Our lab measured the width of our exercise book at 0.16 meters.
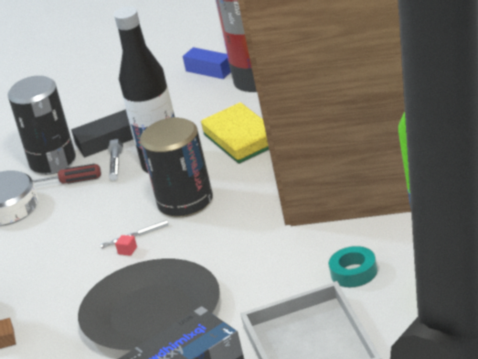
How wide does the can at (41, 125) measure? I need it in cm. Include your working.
Depth ≈ 238.0 cm
Opposite edges: (18, 132), (65, 117)
Apparent size = √((65 − 18)² + (132 − 117)²) = 49 px
Focal length ≈ 1780 px
Real size = depth × apparent size / focal length = 238.0 × 49 / 1780 = 6.6 cm
